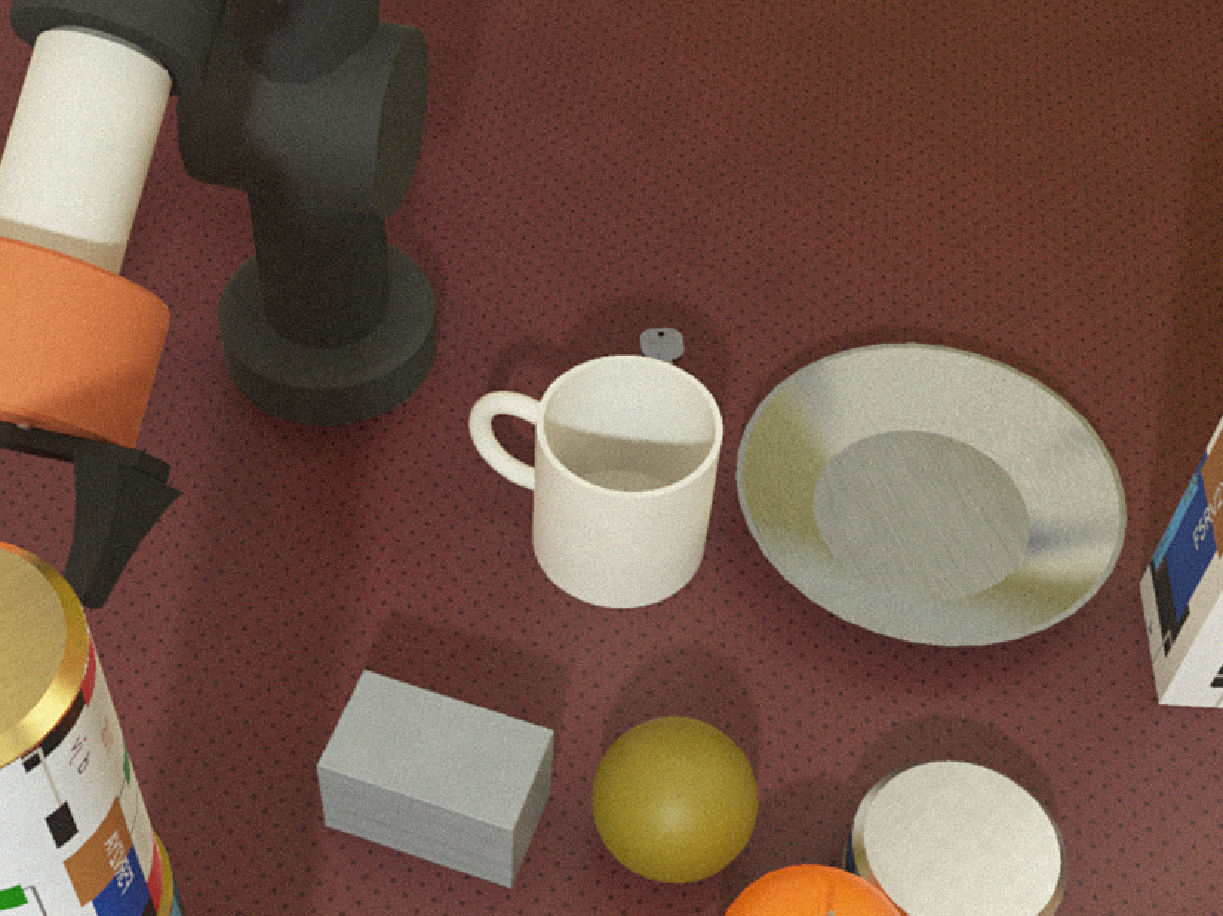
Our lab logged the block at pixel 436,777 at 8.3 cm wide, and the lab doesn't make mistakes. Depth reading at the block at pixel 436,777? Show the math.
True size = 8.3 cm, as given
Edges: (330, 741), (542, 812)
Size in the image = sqrt((542 - 330)**2 + (812 - 741)**2) = 224 px
Focal length ~ 1830 px
Depth = focal length * true size / size in the image = 1830 * 8.3 / 224 = 67.8 cm
